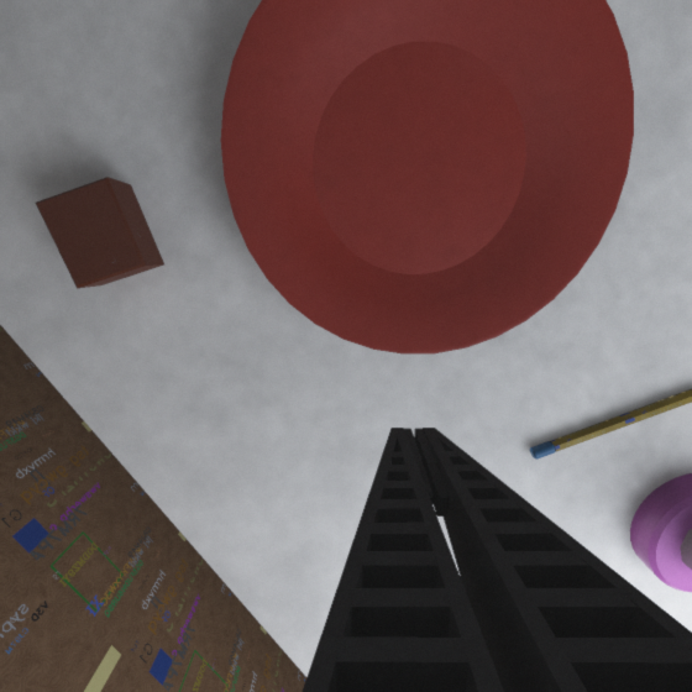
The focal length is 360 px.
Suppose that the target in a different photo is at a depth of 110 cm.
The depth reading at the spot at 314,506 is 27 cm.
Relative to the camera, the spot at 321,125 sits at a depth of 20 cm.
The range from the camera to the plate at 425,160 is 21 cm.
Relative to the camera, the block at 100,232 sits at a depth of 20 cm.
